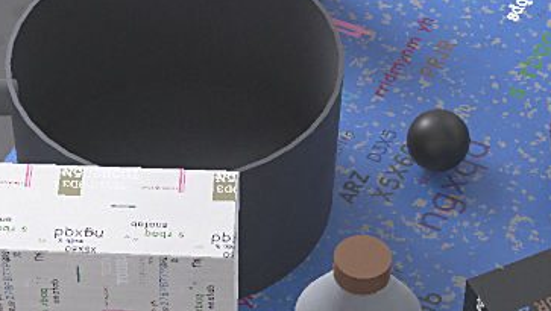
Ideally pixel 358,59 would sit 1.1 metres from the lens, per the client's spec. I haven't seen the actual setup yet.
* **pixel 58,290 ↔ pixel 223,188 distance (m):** 0.096
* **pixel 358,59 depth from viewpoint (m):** 1.556
